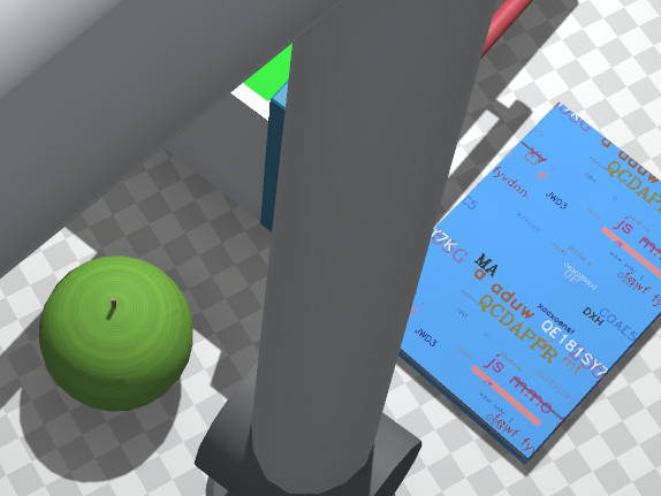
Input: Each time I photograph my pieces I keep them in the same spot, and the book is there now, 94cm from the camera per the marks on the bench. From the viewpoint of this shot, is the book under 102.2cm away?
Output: yes
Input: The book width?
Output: Width-wise, the book comes in at 10.5cm.
